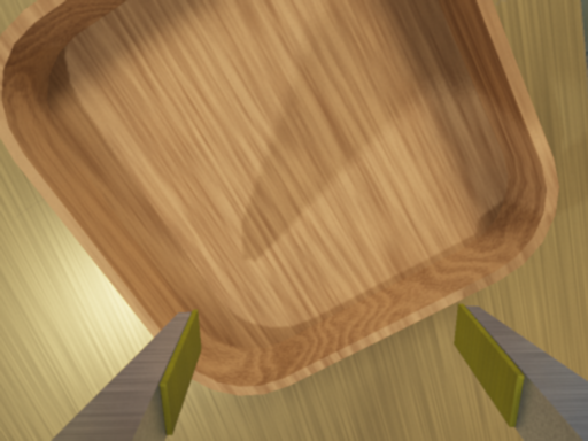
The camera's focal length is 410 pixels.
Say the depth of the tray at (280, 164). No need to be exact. 0.13 meters.
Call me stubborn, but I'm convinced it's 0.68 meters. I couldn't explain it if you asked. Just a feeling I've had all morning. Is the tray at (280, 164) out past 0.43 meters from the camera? No.
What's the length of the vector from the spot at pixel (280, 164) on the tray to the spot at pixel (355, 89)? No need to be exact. 0.03 meters.
